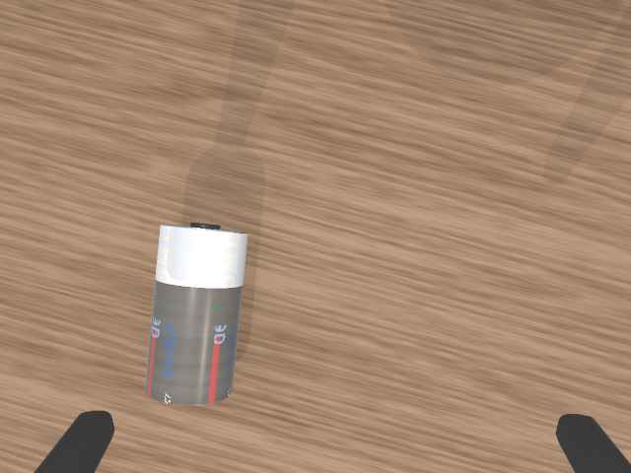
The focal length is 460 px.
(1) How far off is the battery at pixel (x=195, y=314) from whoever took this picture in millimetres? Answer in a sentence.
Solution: Along the camera's viewing axis, the battery at pixel (x=195, y=314) is 127 mm out.
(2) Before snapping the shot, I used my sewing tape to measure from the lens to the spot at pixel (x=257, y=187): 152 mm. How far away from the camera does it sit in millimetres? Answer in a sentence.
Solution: The spot at pixel (x=257, y=187) sits 152 mm from the camera.
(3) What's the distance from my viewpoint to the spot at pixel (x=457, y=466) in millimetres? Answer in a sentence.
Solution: The scene depth at the spot at pixel (x=457, y=466) is 151 mm.
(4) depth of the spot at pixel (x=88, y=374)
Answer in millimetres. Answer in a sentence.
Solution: The distance from the camera to the spot at pixel (x=88, y=374) is 154 mm.
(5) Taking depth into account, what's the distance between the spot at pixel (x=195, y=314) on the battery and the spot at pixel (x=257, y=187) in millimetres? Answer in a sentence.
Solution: A straight line from the spot at pixel (x=195, y=314) on the battery to the spot at pixel (x=257, y=187) would be 48 mm long.
